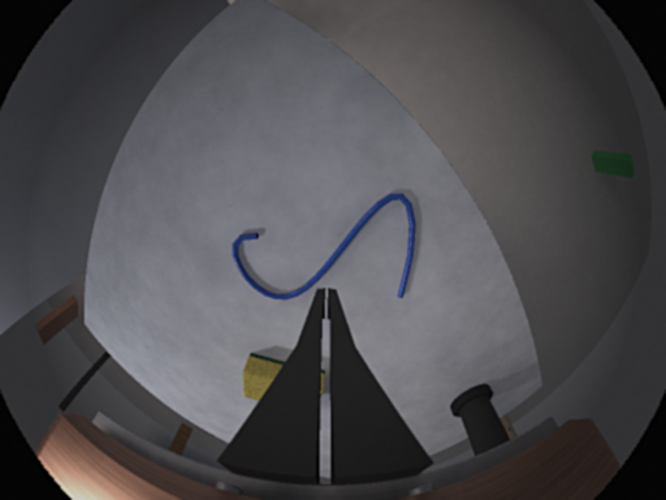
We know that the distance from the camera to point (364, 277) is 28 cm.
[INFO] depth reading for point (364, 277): 28 cm
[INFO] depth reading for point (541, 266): 140 cm
